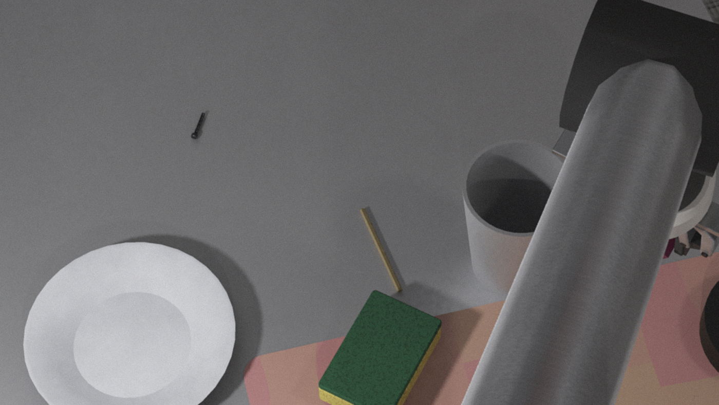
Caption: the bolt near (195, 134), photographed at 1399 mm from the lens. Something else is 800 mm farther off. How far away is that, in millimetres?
2199
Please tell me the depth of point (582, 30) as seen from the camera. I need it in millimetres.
1457
